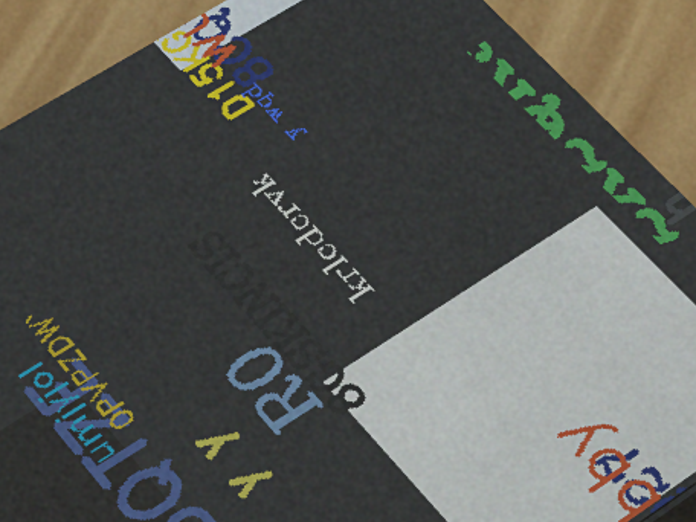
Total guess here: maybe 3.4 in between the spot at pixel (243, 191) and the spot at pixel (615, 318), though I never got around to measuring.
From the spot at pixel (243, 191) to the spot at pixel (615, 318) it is 2.8 in.
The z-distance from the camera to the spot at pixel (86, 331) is 17.5 in.
